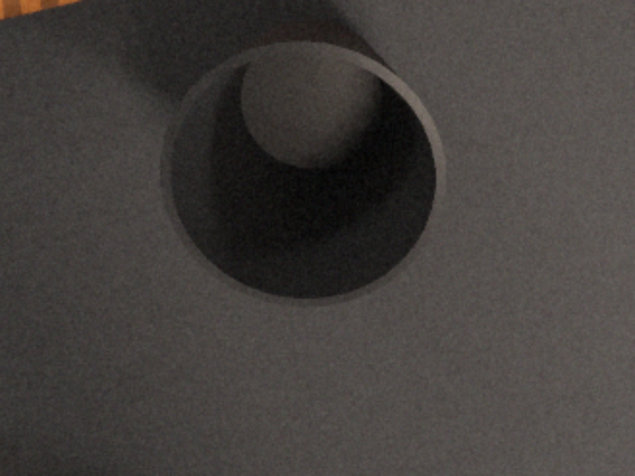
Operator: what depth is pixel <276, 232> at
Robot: about 11.1 inches
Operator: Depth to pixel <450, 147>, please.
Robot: about 12.5 inches
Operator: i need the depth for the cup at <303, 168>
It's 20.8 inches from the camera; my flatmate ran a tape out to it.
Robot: 20.8 inches
